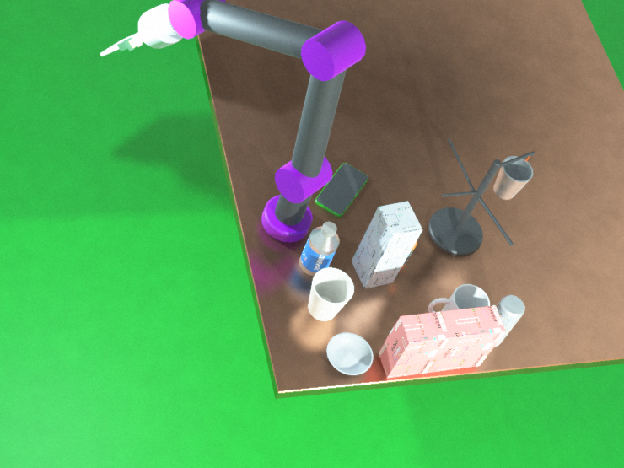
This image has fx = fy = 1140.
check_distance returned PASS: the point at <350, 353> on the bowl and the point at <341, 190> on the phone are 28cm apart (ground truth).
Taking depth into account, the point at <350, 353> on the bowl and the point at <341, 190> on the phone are 28cm apart.
